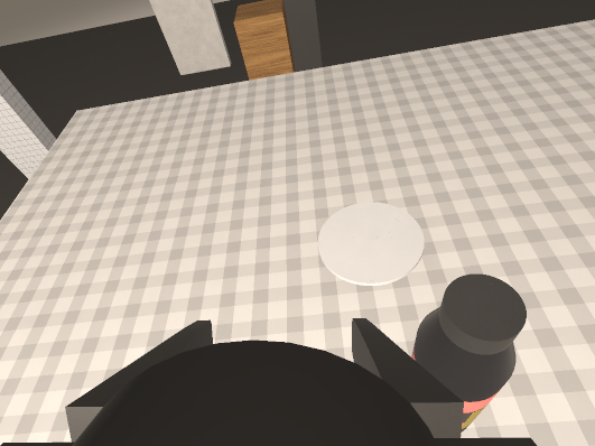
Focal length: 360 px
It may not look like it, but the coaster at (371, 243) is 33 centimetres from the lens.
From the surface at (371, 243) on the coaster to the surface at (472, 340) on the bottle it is 19.7 centimetres.
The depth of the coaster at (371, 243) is 33 centimetres.
